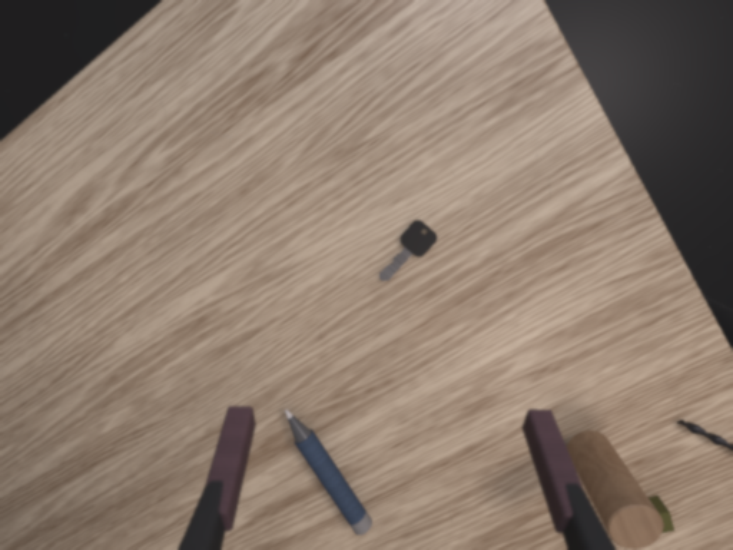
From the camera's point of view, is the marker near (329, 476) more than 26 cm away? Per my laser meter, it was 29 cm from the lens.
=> yes
